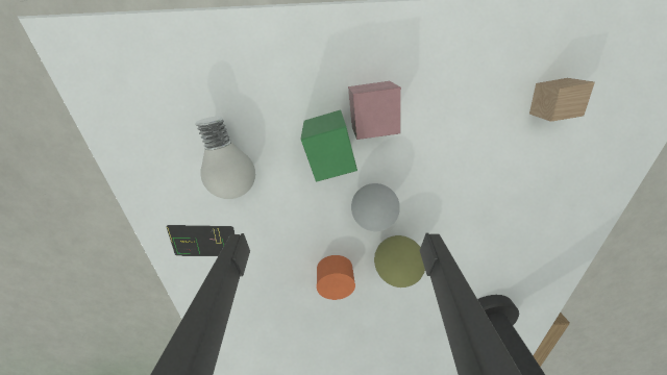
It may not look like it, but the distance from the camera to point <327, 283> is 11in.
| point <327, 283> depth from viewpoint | 11in |
